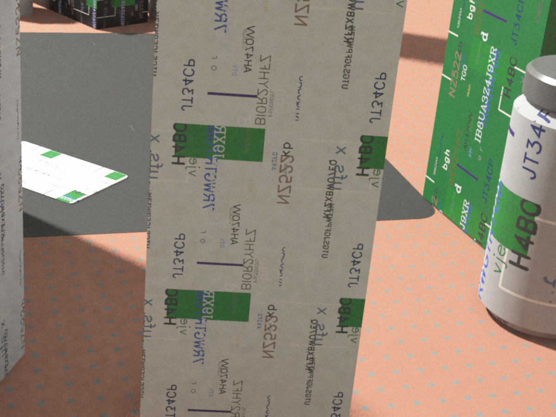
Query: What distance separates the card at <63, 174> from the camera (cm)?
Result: 62.6 centimetres
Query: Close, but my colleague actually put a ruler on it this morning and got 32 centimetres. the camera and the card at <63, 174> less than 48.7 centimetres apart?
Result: Yes
